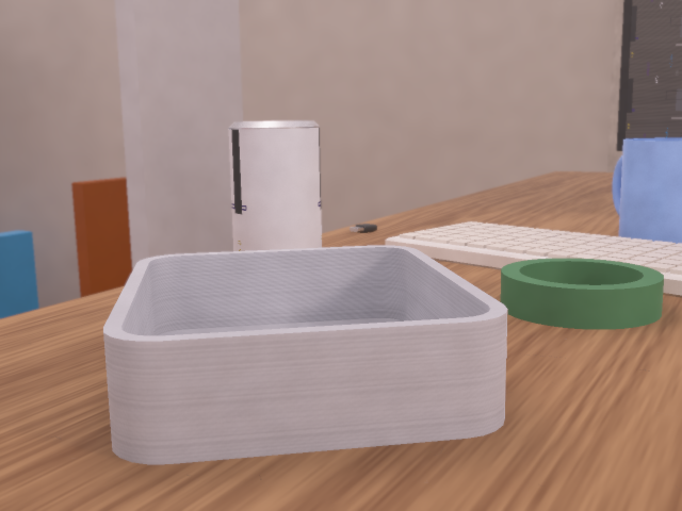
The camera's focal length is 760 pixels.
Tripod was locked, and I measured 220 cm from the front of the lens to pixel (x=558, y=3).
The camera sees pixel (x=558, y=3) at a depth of 220 cm.
